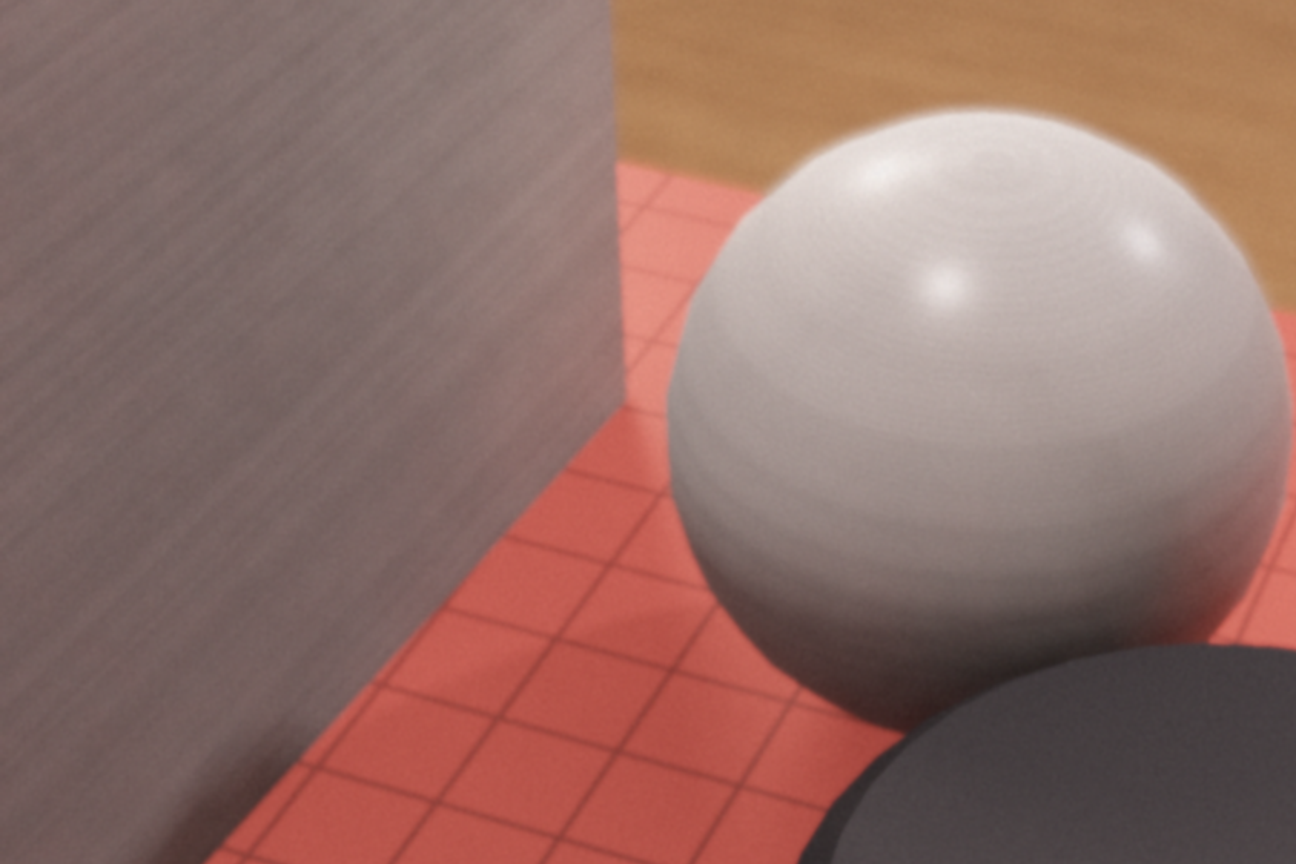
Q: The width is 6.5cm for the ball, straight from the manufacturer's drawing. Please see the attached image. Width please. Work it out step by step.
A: True size ≈ 6.5 cm (given)
Answer: 6.5 cm
